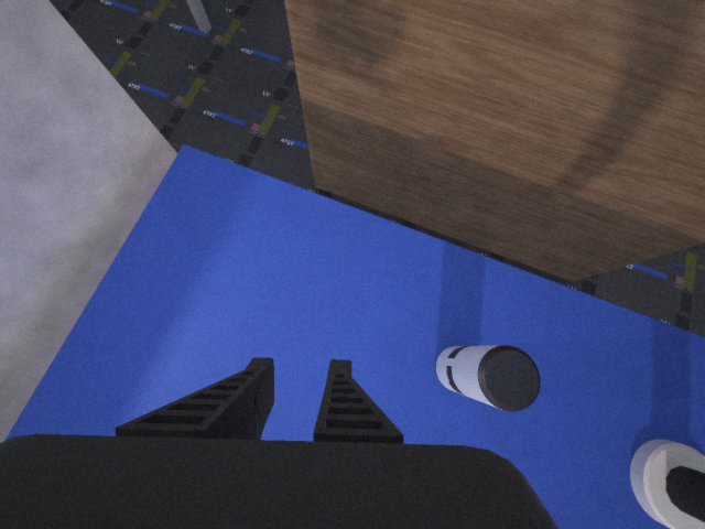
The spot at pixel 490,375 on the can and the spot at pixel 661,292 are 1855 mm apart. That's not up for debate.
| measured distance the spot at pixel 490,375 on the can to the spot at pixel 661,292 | 1855 mm |
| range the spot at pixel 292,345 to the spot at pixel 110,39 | 2365 mm |
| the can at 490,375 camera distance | 352 mm |
